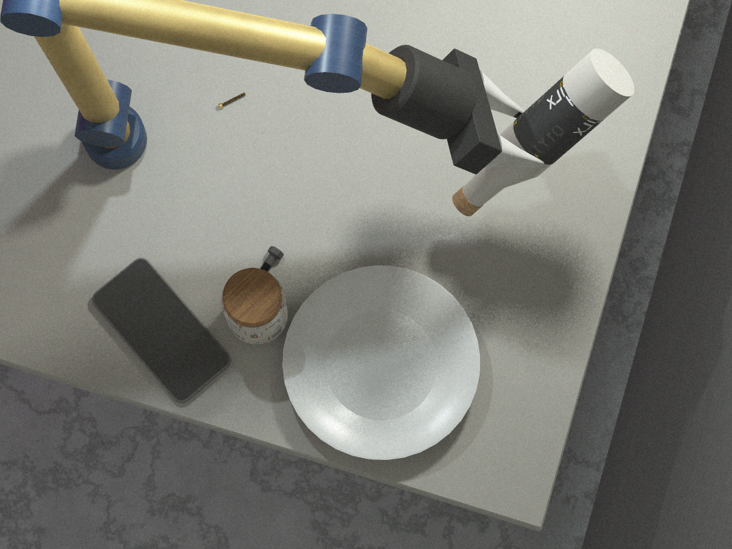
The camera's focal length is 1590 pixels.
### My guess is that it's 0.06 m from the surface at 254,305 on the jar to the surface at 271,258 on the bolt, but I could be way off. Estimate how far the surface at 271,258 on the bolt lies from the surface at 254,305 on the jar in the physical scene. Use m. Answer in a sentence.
A string stretched from the surface at 254,305 on the jar to the surface at 271,258 on the bolt would measure 0.11 m.

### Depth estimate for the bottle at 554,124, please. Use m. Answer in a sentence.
The scene depth at the bottle at 554,124 is 1.6 m.

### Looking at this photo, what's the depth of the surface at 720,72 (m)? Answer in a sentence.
The surface at 720,72 has a depth from the camera of 2.59 m.

